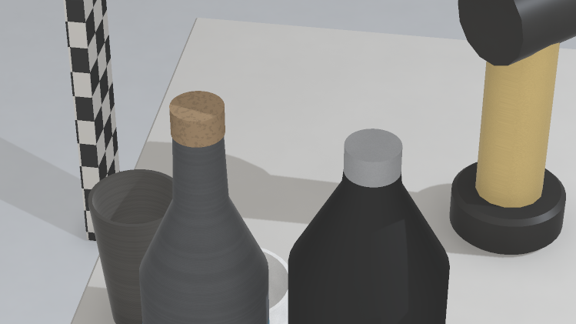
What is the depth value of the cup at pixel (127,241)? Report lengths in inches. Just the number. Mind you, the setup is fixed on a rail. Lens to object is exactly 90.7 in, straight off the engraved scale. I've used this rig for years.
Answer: 90.7
